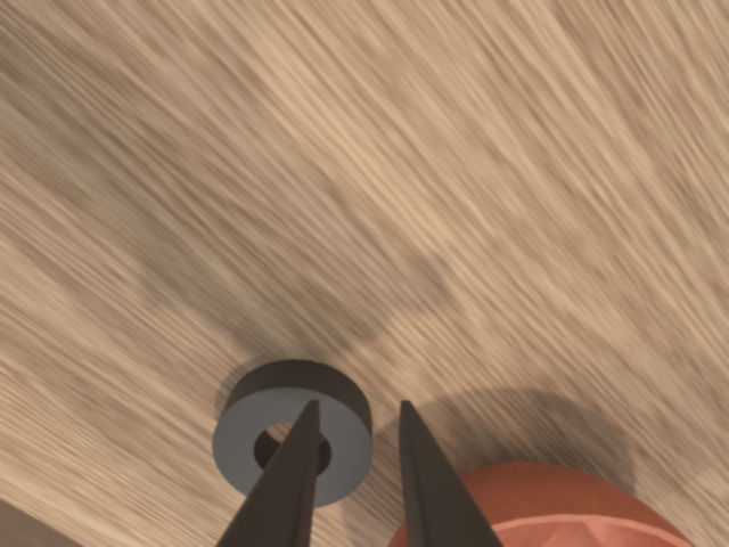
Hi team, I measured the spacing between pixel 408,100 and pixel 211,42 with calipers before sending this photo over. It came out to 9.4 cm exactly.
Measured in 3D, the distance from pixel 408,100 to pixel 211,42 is 9.4 cm.
